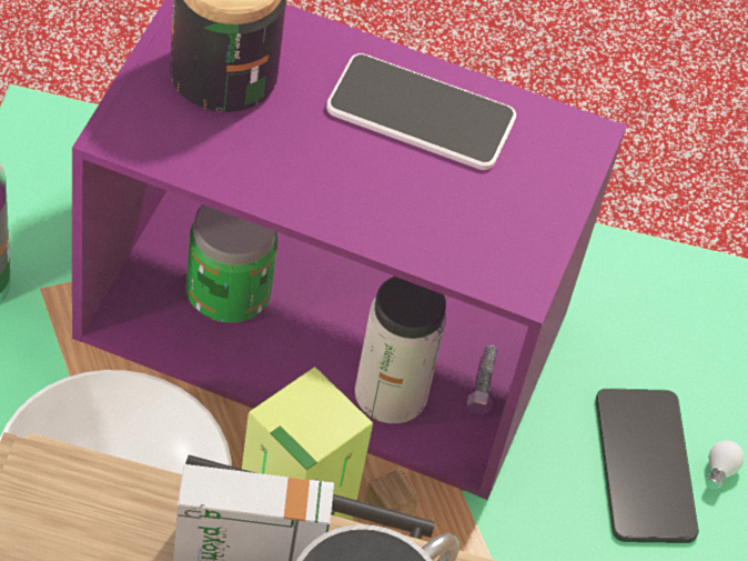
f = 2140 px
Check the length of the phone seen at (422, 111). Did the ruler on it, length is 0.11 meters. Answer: 0.11 meters.
